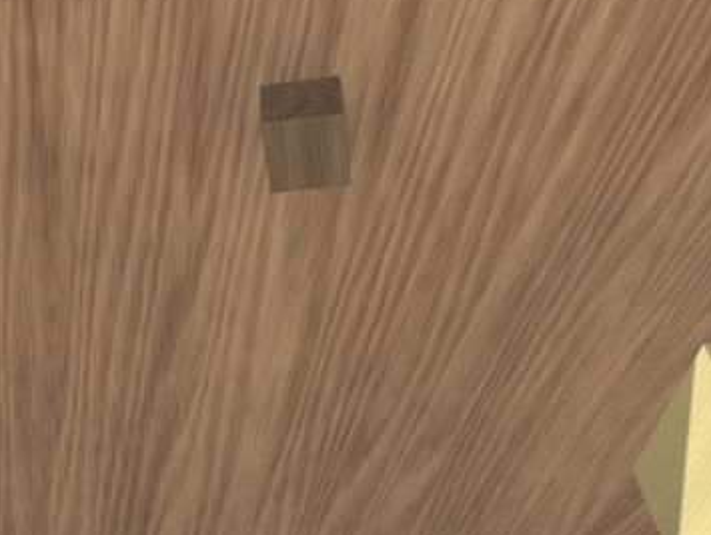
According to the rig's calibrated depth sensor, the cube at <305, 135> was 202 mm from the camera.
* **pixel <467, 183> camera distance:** 243 mm
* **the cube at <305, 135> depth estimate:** 202 mm
